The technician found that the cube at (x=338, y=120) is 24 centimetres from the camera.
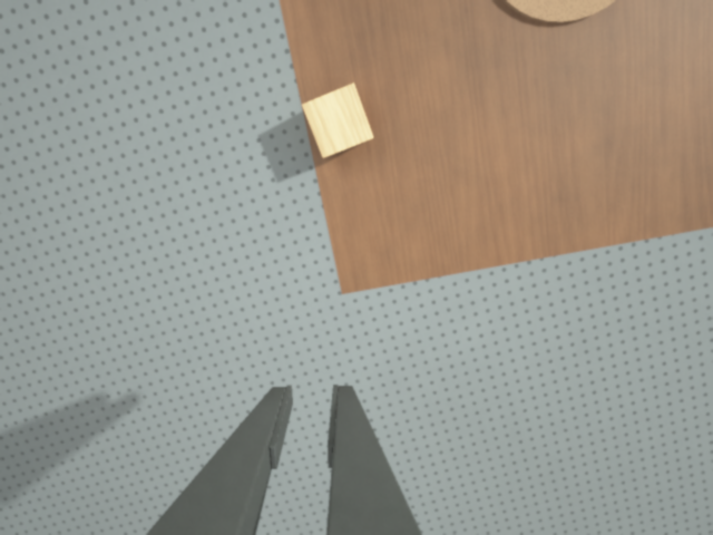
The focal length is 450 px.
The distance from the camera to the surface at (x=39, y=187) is 28 centimetres.
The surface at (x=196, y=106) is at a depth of 27 centimetres.
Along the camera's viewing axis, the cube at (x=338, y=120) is 24 centimetres out.
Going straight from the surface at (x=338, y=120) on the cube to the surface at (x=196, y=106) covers 9 centimetres.
